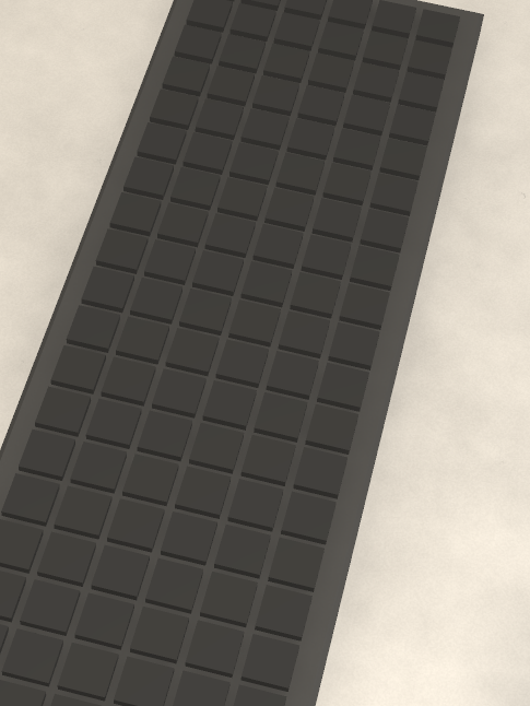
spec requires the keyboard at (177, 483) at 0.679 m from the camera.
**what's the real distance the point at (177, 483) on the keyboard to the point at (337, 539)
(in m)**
0.059 m

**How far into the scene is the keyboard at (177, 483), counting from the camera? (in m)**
0.639 m

